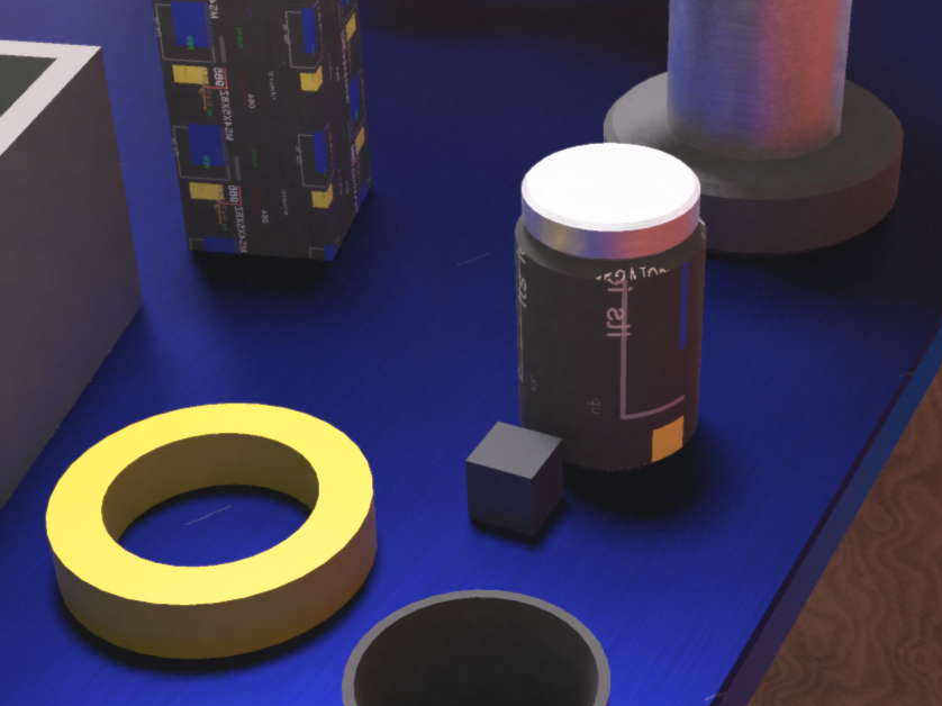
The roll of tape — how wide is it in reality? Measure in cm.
Roughly 11 centimetres.
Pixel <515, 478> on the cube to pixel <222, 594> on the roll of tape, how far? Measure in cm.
Roughly 11 centimetres.
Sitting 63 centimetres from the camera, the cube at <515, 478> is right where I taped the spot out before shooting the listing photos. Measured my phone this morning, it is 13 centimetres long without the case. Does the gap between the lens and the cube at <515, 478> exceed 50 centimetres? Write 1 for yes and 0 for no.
1
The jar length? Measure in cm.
Roughly 12 centimetres.
